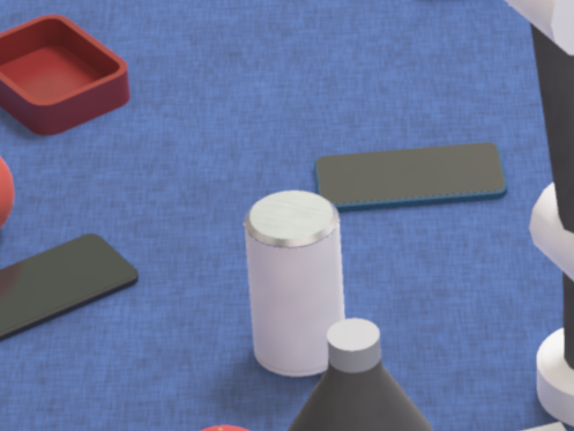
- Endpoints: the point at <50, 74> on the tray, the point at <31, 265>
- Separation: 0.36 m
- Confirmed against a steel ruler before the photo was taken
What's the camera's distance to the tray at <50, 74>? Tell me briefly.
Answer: That's 3.65 m.
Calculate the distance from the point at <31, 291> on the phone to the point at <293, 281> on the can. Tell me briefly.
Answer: I get 0.32 m.
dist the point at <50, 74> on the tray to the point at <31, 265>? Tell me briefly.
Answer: I get 0.36 m.
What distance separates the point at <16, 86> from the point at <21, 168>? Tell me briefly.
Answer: I get 0.11 m.
